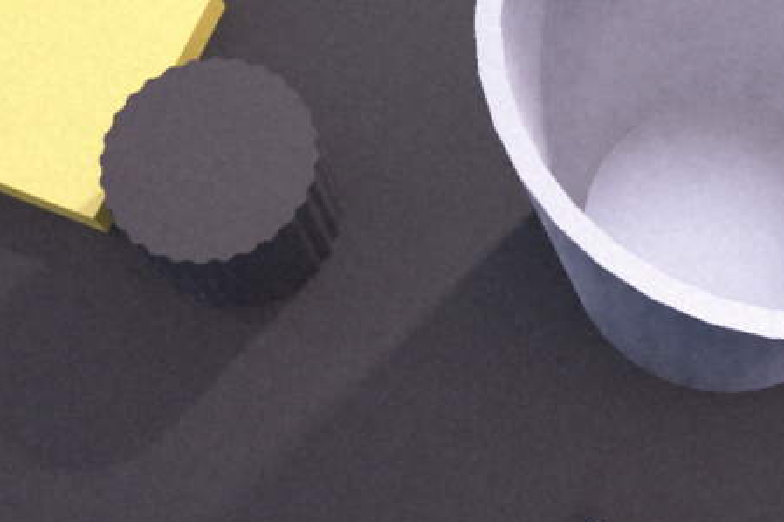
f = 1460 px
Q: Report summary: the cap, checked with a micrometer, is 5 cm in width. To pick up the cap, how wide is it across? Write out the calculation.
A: Physical size ≈ 5.0 cm (as stated)
Answer: 5.0 cm
